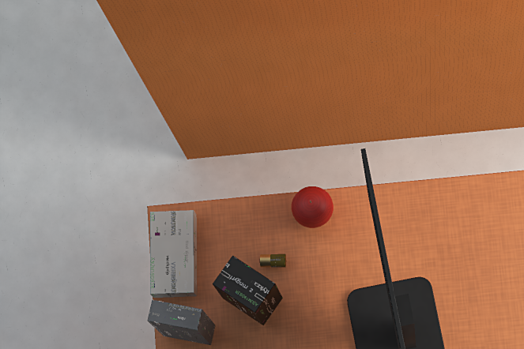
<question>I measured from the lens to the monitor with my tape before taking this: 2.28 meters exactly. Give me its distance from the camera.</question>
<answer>2.28 meters</answer>
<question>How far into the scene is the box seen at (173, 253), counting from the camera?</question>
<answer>About 2.29 meters</answer>
